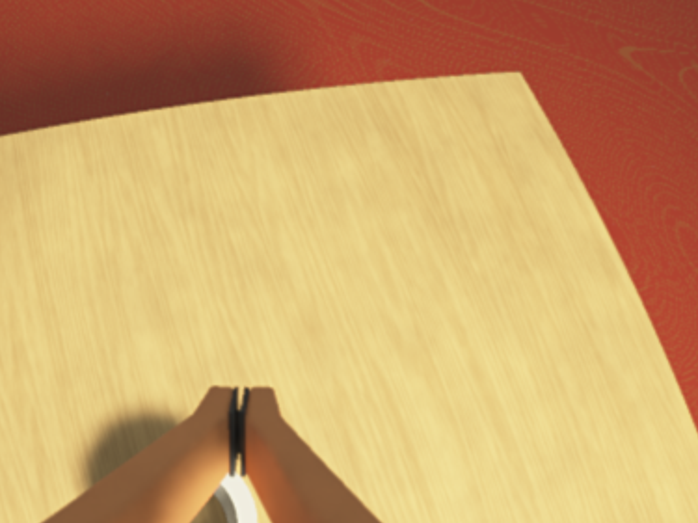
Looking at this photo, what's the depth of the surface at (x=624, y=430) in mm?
About 609 millimeters.
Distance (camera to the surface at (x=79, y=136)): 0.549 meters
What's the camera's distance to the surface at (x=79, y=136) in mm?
549 millimeters.
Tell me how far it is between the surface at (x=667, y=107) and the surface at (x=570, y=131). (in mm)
About 509 millimeters.
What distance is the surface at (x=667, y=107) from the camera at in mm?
About 2156 millimeters.
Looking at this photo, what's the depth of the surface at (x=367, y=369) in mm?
About 532 millimeters.
